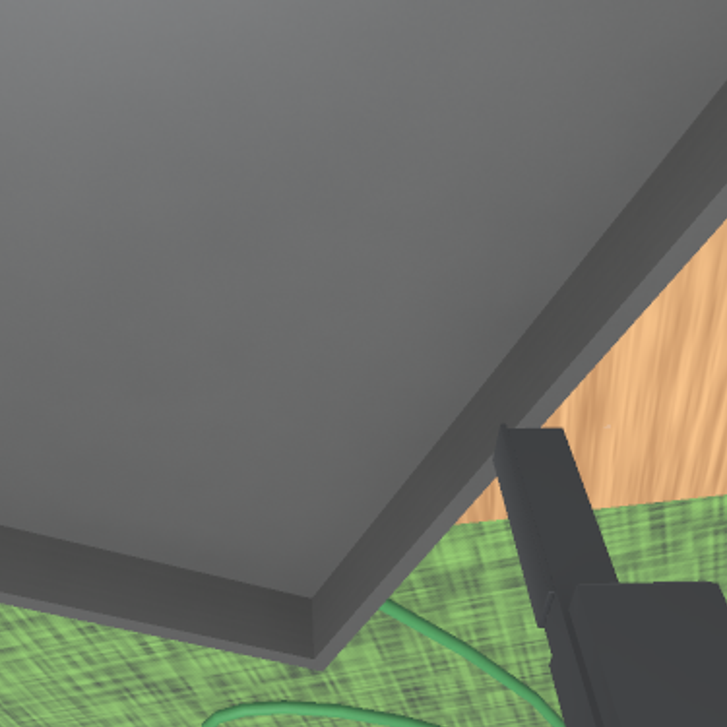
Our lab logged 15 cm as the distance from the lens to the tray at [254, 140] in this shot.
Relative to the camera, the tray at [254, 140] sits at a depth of 15 cm.
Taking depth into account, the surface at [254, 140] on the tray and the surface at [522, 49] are 5 cm apart.
